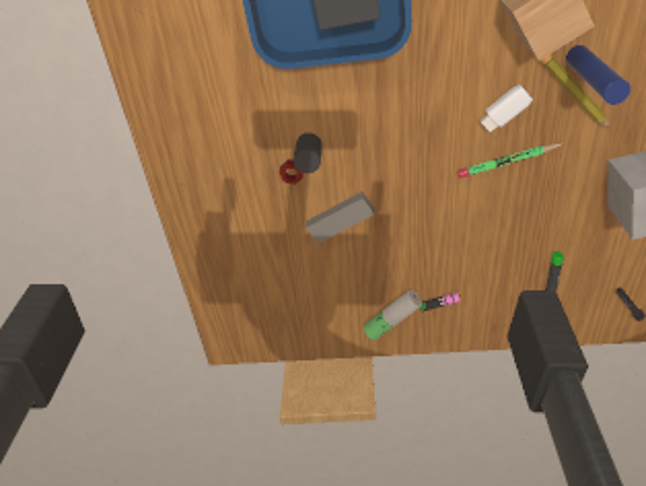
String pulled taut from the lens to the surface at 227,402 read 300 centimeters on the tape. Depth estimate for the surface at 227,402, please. It's 300 centimeters.
